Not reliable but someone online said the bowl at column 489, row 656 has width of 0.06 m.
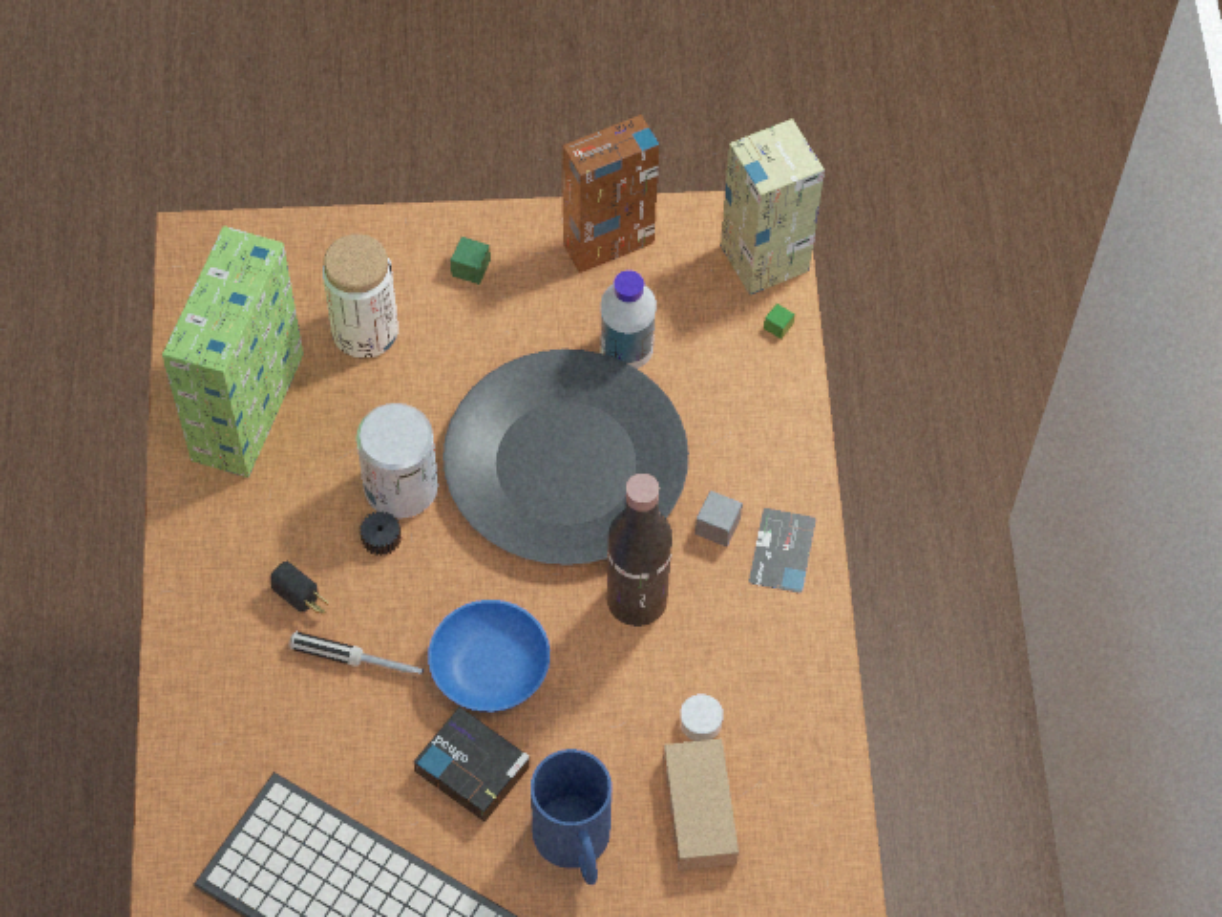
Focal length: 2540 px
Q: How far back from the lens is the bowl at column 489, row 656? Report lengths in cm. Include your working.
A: Actual span ≈ 11.6 cm
Edge pixels: (428, 656), (548, 656)
Span in pixels = 548 - 428 = 120 px
Distance from the camera = focal length × actual span / span in pixels = 2540 × 11.6 / 120 = 245.5 cm
